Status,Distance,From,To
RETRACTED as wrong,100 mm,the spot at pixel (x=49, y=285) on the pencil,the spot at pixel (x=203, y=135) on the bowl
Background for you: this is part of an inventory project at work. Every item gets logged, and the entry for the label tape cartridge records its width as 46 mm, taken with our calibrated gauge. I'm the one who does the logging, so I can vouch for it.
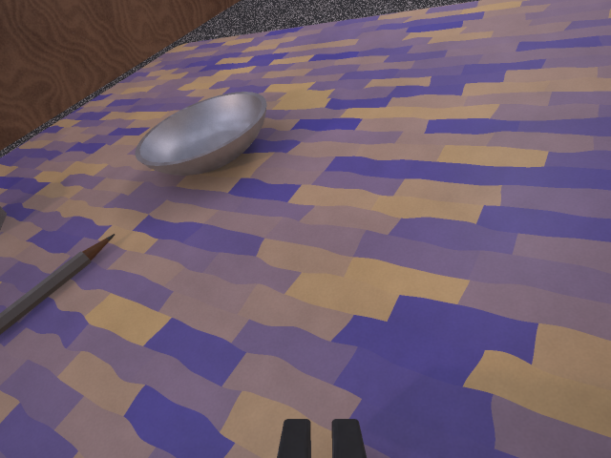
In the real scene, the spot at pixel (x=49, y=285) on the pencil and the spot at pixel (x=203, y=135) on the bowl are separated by 132 mm, point to point.
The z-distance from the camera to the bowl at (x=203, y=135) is 288 mm.
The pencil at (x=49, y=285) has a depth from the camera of 206 mm.
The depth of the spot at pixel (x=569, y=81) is 217 mm.
